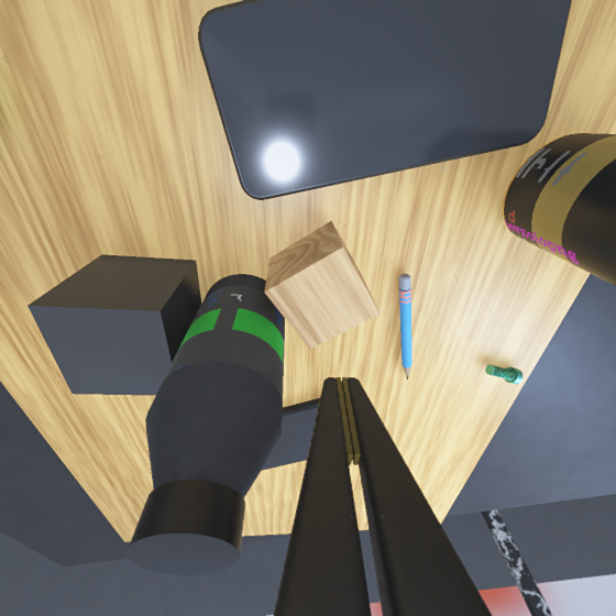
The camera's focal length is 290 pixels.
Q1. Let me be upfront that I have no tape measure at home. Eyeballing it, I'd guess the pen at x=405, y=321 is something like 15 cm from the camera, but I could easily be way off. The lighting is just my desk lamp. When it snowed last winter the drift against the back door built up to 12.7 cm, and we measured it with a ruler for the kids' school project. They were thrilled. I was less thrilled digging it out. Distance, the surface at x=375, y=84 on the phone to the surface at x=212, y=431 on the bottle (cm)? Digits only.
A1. 14.9

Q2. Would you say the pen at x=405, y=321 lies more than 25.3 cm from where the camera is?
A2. no

